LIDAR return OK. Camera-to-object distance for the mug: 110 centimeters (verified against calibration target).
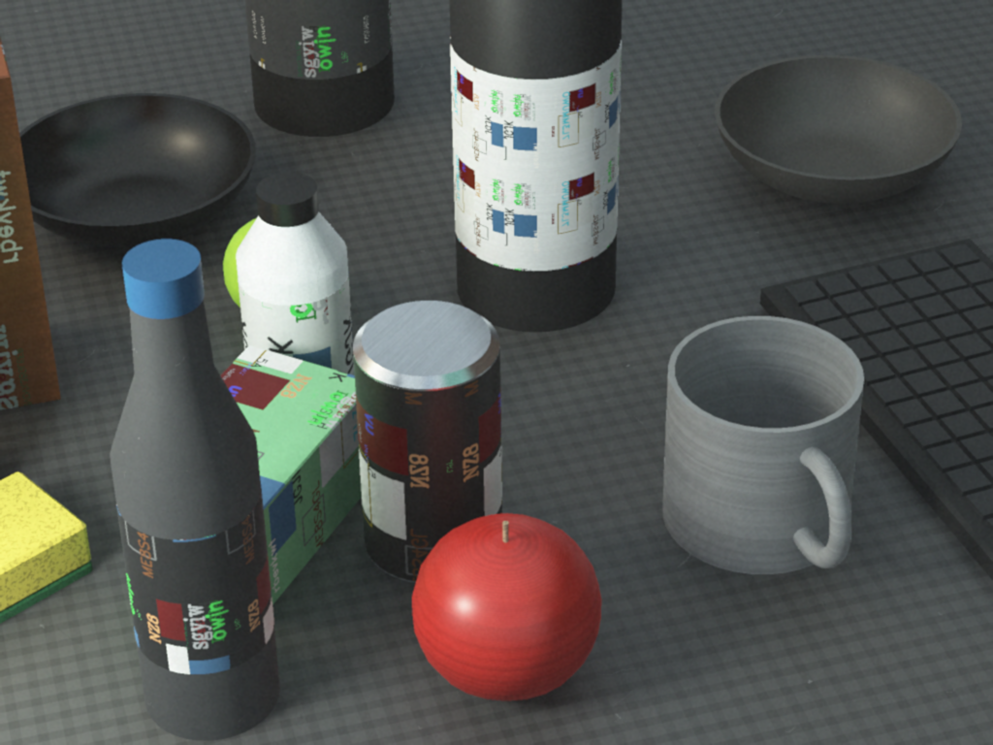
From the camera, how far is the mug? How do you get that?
Depth = 110.0 cm (given)
No estimate is needed, so the answer is 110.0 cm.
